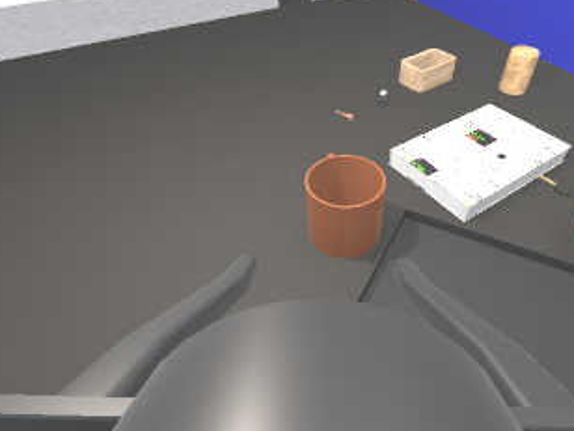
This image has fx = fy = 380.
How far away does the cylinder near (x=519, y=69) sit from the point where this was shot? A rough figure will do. 65 cm.
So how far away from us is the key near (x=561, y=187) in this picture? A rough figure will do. 50 cm.
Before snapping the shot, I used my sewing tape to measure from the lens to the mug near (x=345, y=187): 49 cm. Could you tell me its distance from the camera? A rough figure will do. 49 cm.
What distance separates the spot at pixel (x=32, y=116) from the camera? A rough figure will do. 76 cm.
